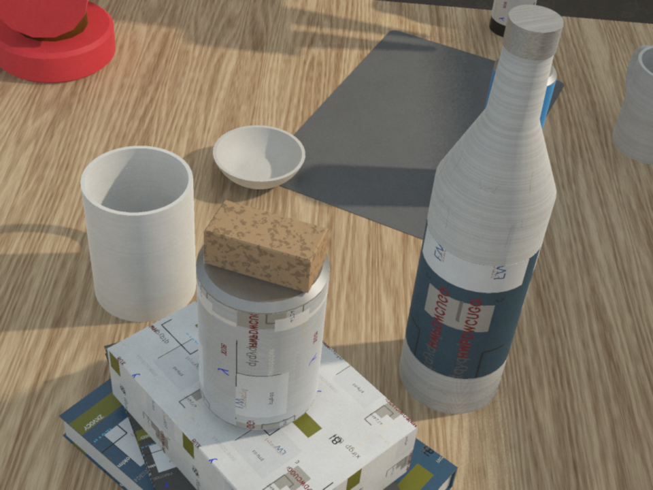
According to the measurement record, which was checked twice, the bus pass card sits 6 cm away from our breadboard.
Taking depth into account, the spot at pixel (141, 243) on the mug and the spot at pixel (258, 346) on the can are 20 cm apart.
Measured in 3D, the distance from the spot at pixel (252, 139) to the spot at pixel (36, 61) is 24 cm.
